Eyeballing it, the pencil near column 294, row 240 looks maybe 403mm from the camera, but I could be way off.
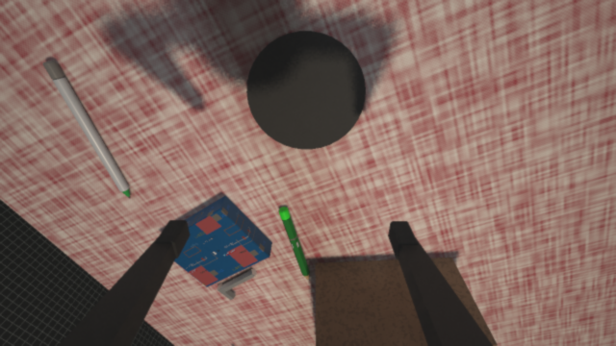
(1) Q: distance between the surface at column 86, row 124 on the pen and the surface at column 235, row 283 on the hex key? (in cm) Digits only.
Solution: 21.6
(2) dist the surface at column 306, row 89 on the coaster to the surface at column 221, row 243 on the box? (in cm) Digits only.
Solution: 16.8
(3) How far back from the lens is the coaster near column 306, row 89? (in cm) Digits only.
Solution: 22.8
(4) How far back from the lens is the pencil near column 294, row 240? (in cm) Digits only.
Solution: 30.3
